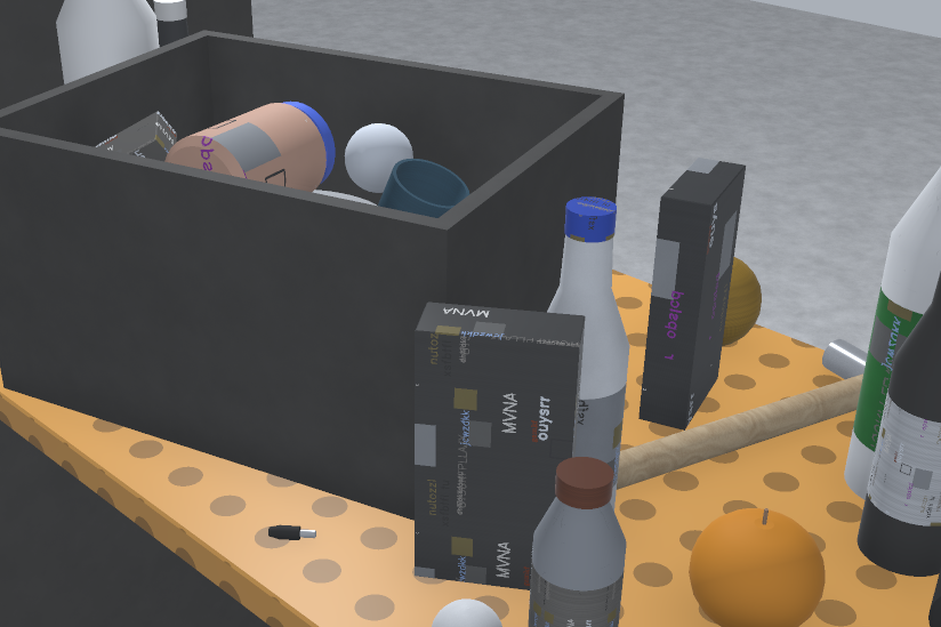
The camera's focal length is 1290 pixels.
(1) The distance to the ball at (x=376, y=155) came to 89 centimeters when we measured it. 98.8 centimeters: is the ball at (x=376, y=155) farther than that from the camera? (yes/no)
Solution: No
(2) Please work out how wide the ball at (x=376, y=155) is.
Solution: 4.7 centimeters
